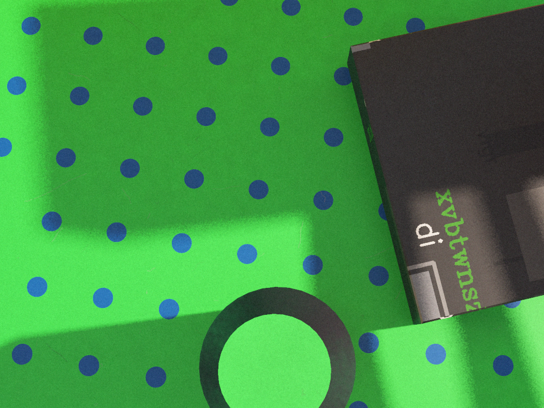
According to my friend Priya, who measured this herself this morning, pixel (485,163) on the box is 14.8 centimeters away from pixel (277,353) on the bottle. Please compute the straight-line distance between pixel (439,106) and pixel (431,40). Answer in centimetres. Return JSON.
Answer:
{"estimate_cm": 2.6}
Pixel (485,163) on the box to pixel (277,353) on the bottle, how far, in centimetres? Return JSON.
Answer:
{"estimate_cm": 14.8}
